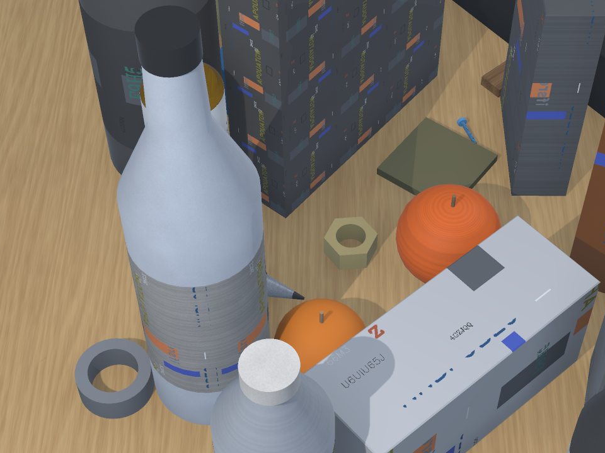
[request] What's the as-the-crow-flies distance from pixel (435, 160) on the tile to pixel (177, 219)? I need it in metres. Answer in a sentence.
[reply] As the crow flies, pixel (435, 160) on the tile to pixel (177, 219) is 0.324 metres.
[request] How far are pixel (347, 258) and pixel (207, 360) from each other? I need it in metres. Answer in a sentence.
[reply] The straight-line distance between pixel (347, 258) and pixel (207, 360) is 0.16 metres.
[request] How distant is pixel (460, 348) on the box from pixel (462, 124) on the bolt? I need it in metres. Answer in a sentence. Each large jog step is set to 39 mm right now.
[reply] Measured in 3D, the distance from pixel (462, 124) on the bolt to pixel (460, 348) on the box is 0.267 metres.
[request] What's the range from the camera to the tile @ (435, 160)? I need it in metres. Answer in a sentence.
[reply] The camera depth at the tile @ (435, 160) is 0.906 metres.
